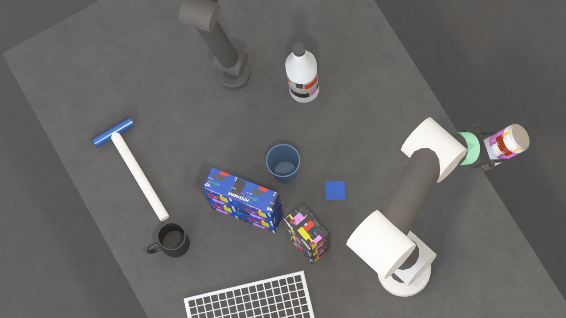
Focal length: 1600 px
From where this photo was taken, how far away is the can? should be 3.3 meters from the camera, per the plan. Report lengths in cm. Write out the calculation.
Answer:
Real size: about 10.0 cm
Edges: (488, 153), (527, 133)
Apparent size = sqrt((527 - 488)^2 + (153 - 133)^2) = 44 px
Distance = focal length * real size / apparent size = 1600 * 10.0 / 44 = 363.6 cm
